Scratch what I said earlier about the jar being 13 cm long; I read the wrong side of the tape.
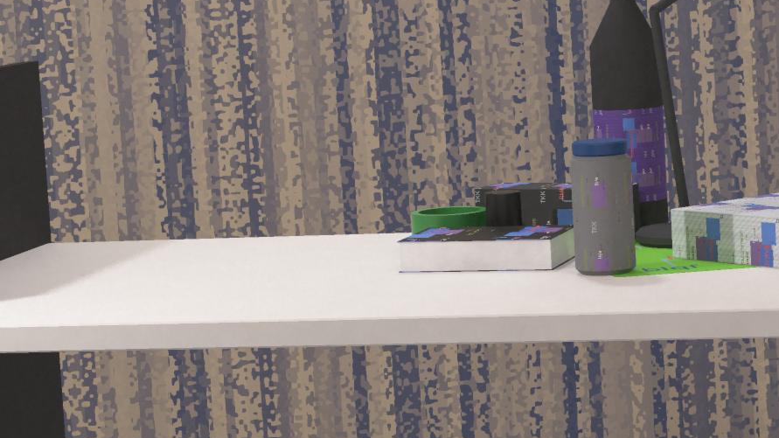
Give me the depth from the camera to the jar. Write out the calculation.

Actual size ≈ 15.0 cm
Edge pixels: (599, 138), (606, 274)
Size in pixels = √((606 − 599)² + (274 − 138)²) = 136 px
Focal length ≈ 2630 px
Distance from the camera = focal length × actual size ÷ size in pixels = 2630 × 15.0 ÷ 136 = 290.1 cm
